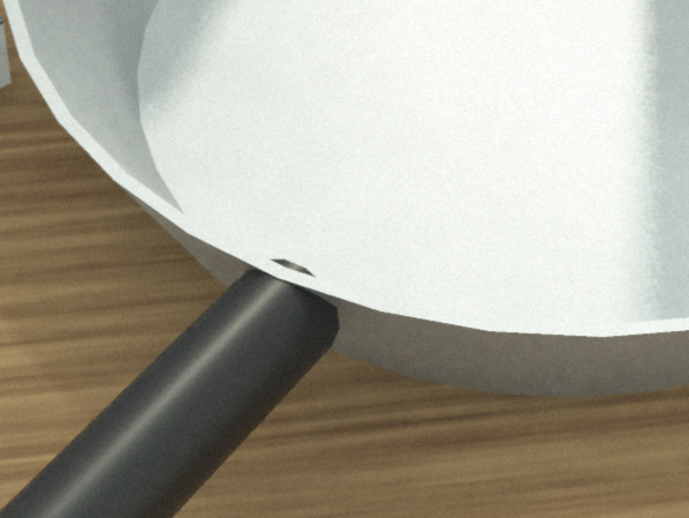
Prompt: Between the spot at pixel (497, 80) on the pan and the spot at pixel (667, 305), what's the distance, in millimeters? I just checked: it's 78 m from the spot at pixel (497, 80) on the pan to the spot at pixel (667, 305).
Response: That 78 m doesn't fit this picture. I'd estimate 78 millimeters.

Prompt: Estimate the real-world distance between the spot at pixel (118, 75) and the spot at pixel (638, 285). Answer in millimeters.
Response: 127 millimeters.

